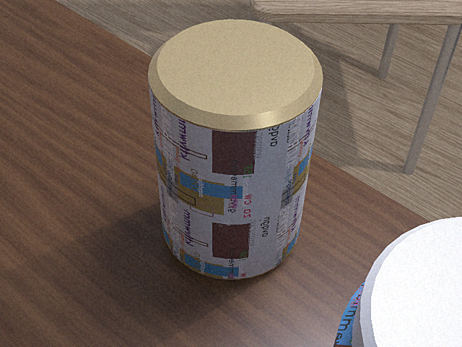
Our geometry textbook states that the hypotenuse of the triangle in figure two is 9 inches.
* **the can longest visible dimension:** 5 inches
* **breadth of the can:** 3 inches
